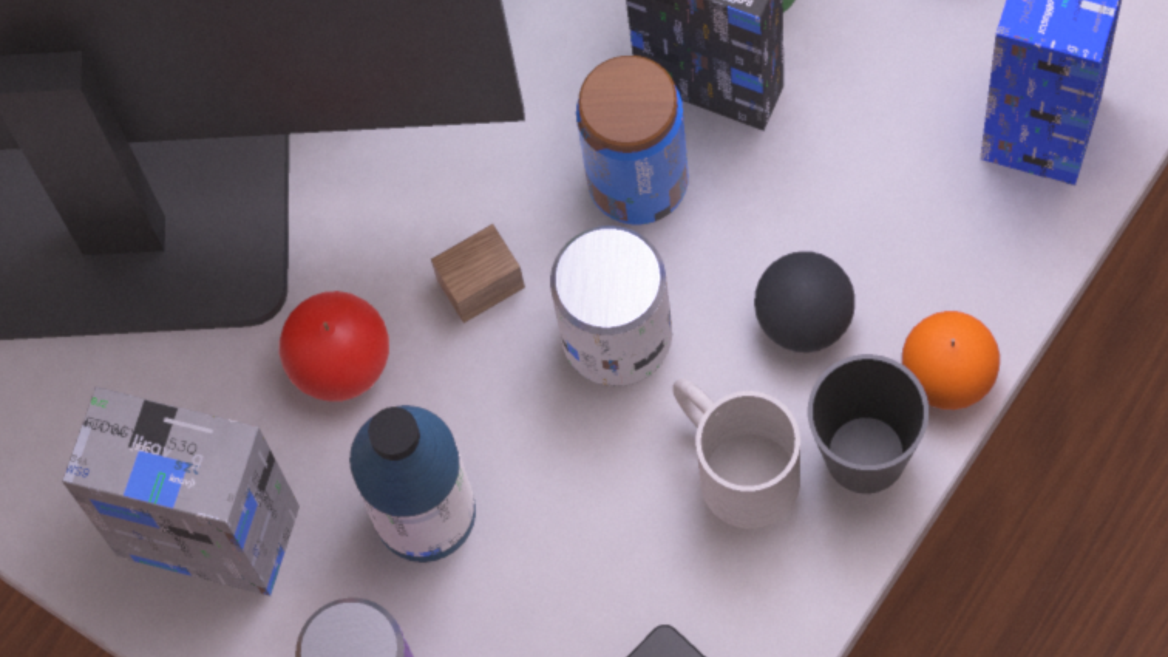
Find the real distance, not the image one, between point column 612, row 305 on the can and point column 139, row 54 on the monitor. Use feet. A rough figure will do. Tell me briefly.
Just about 1 foot.
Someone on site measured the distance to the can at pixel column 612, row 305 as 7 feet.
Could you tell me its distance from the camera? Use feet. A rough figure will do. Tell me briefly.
Depth: 7 feet.
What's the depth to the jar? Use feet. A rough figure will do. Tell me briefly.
7 feet.
